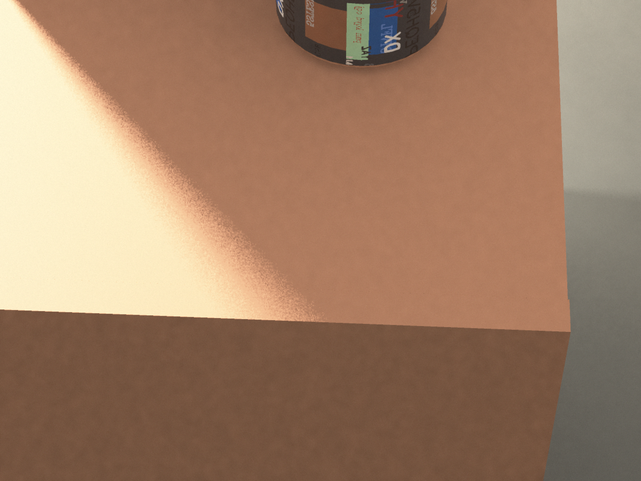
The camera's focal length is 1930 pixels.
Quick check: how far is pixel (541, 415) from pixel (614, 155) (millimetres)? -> 648
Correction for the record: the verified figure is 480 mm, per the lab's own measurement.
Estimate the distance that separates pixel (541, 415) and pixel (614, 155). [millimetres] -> 480
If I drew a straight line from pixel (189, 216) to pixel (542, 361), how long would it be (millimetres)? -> 100
